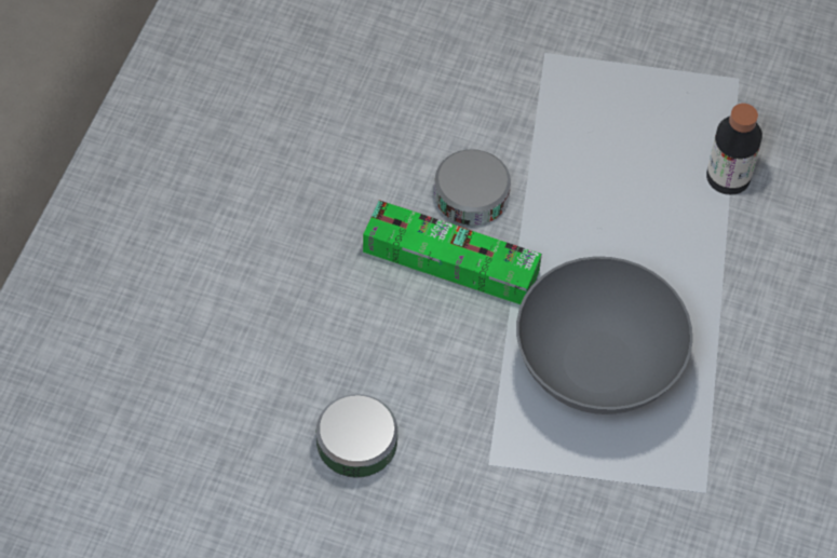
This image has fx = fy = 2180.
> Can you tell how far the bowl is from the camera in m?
2.4 m
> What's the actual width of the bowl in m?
0.2 m
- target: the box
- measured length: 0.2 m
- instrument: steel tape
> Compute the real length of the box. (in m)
0.2 m
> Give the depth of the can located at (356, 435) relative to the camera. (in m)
2.3 m
